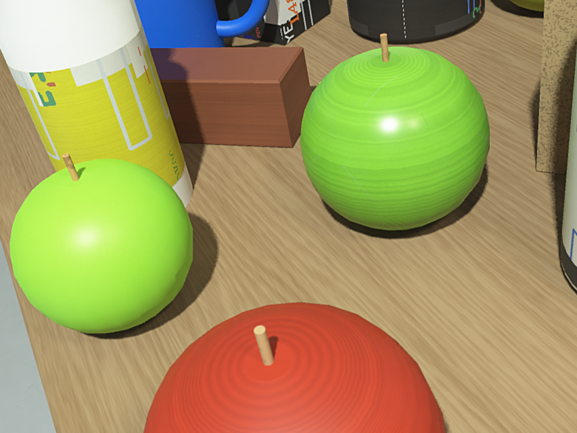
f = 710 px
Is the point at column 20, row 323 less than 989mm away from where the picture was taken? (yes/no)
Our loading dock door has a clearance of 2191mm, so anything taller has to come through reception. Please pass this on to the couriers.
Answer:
No.
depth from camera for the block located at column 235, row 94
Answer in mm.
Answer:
347mm.
